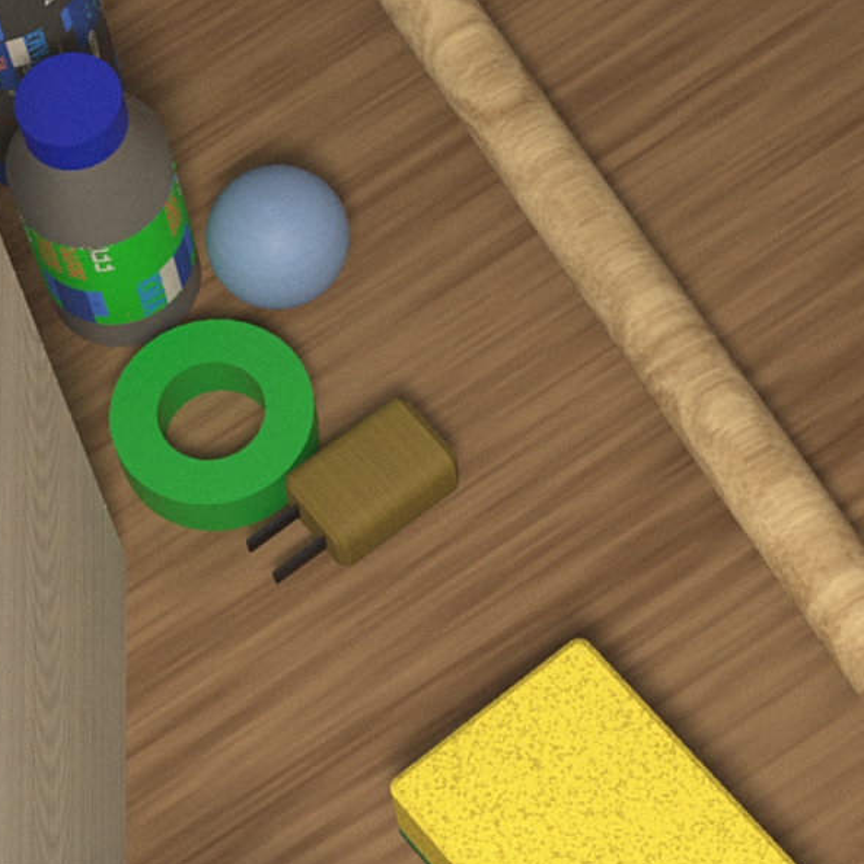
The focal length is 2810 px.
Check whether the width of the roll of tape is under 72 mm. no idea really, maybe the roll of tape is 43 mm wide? yep
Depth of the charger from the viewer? about 796 mm
